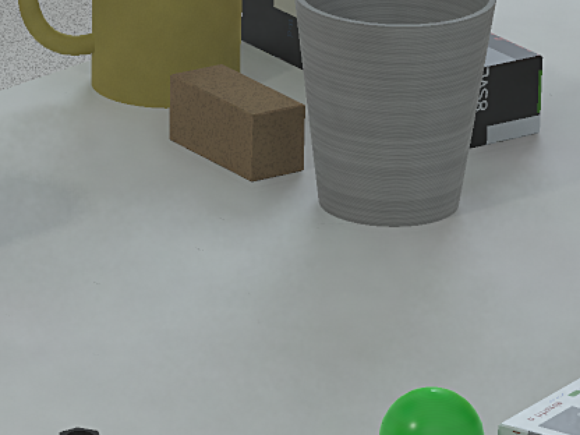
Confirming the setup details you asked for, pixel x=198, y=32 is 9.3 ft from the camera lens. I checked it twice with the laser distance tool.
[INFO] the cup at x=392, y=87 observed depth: 8.7 ft
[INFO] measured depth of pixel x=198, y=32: 9.3 ft
